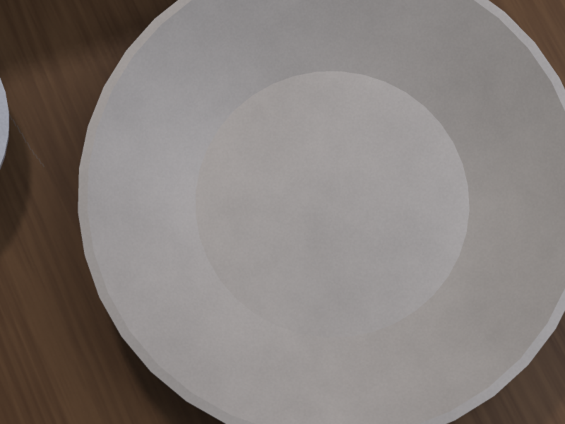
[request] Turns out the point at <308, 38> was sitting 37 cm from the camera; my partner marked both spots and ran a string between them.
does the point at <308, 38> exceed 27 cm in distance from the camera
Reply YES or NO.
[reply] YES
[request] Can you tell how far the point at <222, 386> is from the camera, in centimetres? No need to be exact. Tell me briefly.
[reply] Depth: 33 cm.
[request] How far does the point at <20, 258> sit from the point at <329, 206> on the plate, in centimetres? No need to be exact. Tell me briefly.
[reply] It comes to 10 cm.
